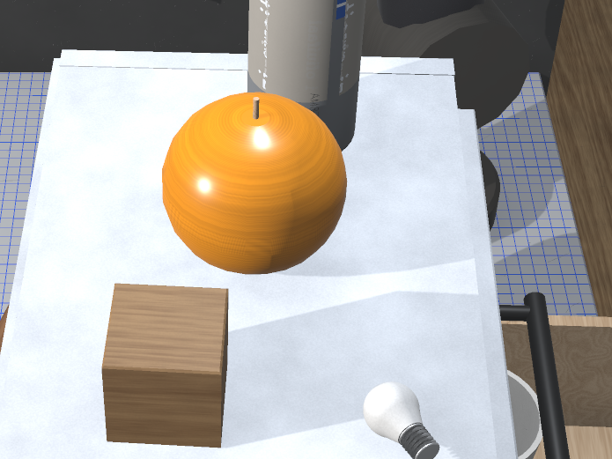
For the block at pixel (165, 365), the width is 5 centimetres.
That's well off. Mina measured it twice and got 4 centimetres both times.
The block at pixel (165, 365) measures 4 centimetres across.
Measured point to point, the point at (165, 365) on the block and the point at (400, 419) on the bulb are 8 centimetres apart.
